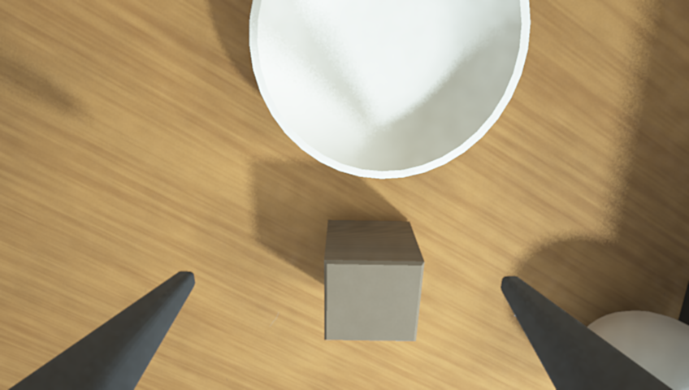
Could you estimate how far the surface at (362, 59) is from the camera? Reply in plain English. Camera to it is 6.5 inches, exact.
That's 6.5 inches.
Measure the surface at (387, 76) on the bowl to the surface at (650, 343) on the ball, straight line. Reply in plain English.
I get 6.7 inches.
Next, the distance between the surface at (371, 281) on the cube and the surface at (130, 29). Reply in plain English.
I get 5.9 inches.
